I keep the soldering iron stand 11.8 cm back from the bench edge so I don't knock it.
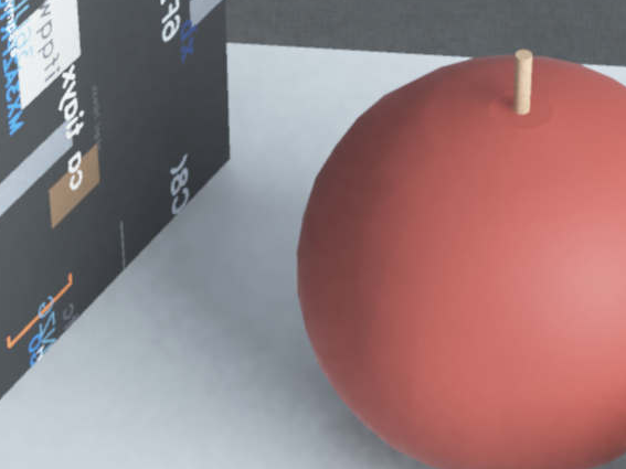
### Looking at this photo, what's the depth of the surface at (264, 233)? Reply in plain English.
Measured from the camera, the surface at (264, 233) is 53.1 cm away.

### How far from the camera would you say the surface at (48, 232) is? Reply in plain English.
The depth of the surface at (48, 232) is 49.3 cm.

